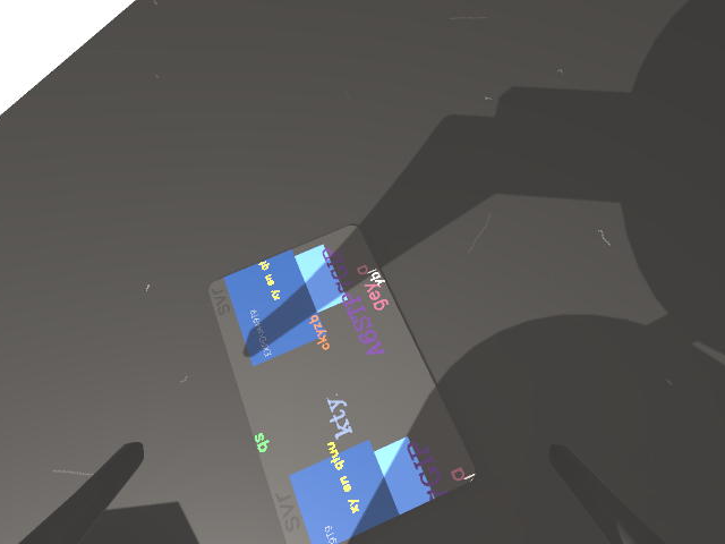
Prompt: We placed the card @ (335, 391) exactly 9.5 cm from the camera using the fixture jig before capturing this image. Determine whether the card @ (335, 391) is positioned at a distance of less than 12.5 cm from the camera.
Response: yep

